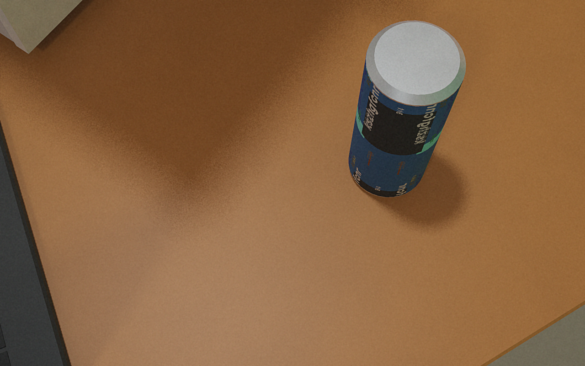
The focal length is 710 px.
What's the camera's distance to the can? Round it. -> Approx. 14 inches.
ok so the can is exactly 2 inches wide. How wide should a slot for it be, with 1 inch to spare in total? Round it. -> 3 inches.
